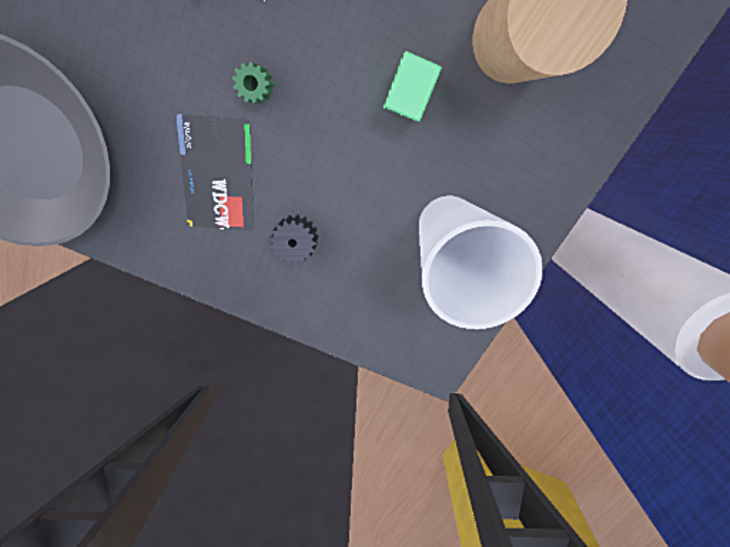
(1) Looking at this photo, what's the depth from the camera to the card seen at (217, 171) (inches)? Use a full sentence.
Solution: Relative to the camera, the card seen at (217, 171) sits at a depth of 12 inches.
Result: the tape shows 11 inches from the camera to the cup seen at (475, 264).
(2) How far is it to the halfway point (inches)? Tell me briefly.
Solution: That would be 5.5 inches.
